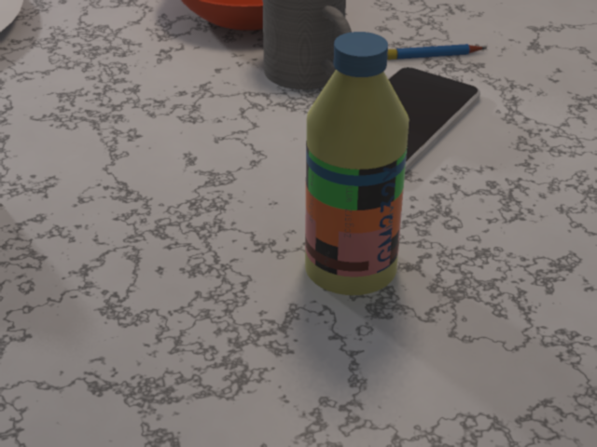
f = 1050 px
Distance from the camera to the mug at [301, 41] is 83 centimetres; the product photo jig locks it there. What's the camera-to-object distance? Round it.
83 centimetres
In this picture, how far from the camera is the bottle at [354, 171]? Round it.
59 centimetres
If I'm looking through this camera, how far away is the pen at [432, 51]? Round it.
90 centimetres
